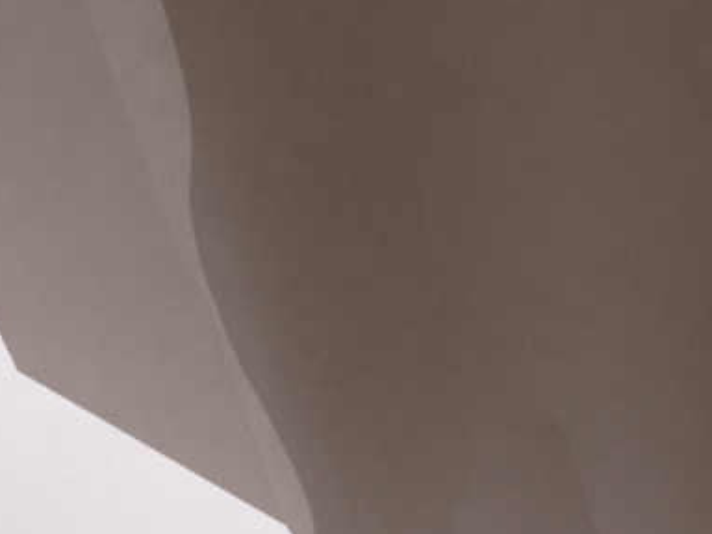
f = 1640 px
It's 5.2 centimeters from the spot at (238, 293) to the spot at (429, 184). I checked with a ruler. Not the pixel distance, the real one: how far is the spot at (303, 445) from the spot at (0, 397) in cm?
14.2 centimeters
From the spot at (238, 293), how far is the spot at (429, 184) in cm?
5.2 centimeters
